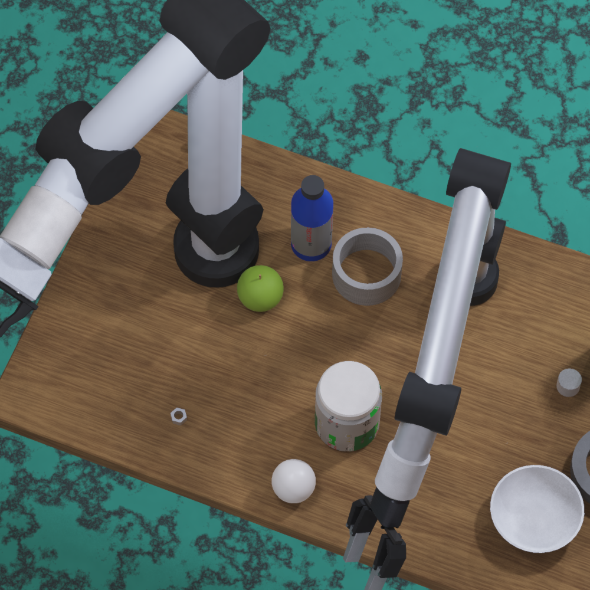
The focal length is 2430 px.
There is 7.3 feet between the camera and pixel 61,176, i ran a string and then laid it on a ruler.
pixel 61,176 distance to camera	7.3 feet.
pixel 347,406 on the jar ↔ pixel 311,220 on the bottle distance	0.7 feet.
